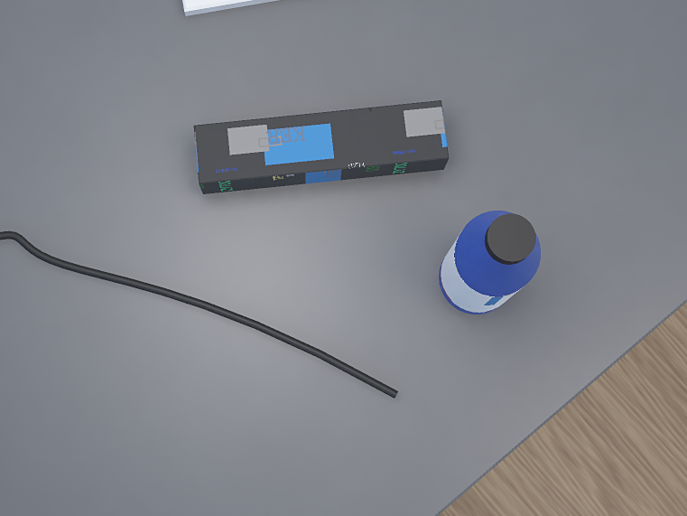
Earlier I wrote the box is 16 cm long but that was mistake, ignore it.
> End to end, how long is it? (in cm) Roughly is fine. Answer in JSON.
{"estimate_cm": 18}
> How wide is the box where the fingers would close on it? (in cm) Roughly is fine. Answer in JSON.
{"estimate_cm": 5}
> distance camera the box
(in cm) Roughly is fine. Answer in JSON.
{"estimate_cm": 94}
